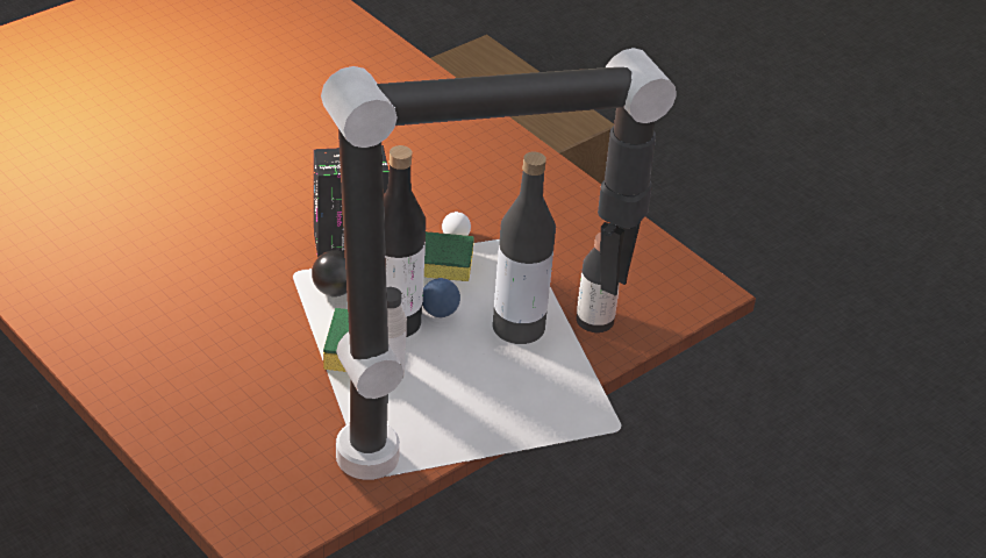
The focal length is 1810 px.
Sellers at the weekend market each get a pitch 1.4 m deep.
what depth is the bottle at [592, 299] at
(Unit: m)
2.56 m.
